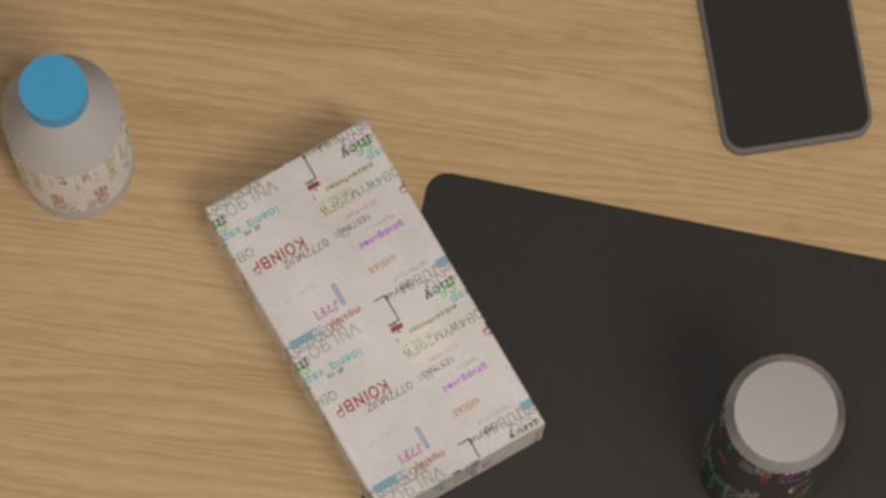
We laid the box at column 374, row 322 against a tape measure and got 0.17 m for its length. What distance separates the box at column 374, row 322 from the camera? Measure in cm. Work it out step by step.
True size ≈ 17.0 cm (given)
Opposite edges: (282, 164), (465, 479)
Apparent size = sqrt((465 - 282)^2 + (479 - 164)^2) = 364 px
Focal length ≈ 3570 px
Depth = focal length * true size / apparent size = 3570 * 17.0 / 364 = 166.7 cm
